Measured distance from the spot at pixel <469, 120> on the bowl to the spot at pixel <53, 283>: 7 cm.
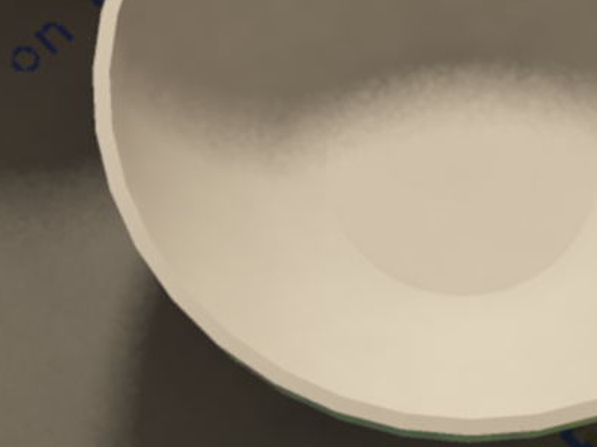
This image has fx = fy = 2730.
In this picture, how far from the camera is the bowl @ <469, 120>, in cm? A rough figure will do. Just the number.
43

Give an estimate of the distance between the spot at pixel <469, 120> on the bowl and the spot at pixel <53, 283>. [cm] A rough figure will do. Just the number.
7

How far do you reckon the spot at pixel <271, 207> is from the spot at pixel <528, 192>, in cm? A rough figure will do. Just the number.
4

